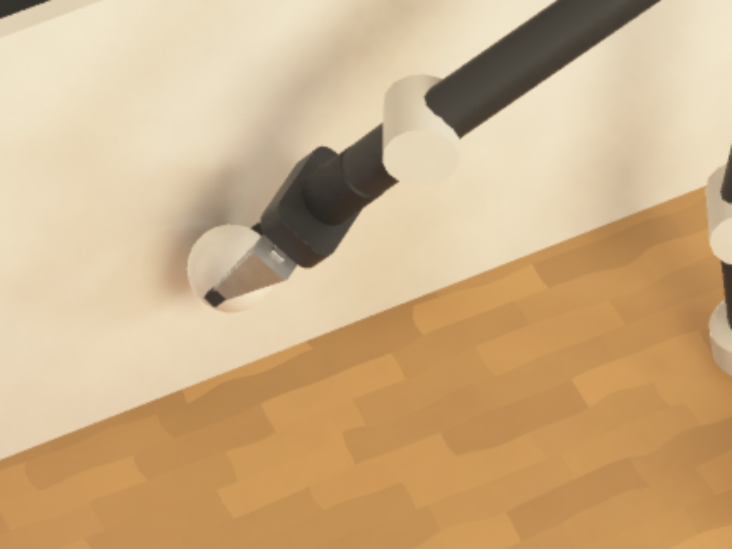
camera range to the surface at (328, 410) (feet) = 9.6
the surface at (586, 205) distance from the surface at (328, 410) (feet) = 0.9
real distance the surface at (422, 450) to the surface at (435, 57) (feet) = 1
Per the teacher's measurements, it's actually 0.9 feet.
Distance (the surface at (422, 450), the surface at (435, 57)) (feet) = 0.9
